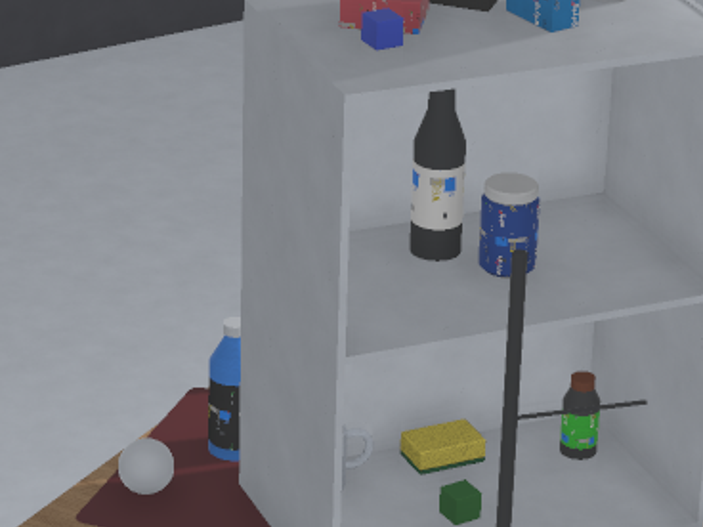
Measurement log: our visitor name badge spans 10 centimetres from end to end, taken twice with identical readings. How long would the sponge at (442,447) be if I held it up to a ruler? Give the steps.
Depth ~ 348.9 cm
Edge pixels: (402, 455), (482, 438)
Apparent size = sqrt((482 - 402)**2 + (455 - 438)**2) = 82 px
Focal length ~ 2860 px
True size = depth * apparent size / focal length = 348.9 * 82 / 2860 = 10.0 cm
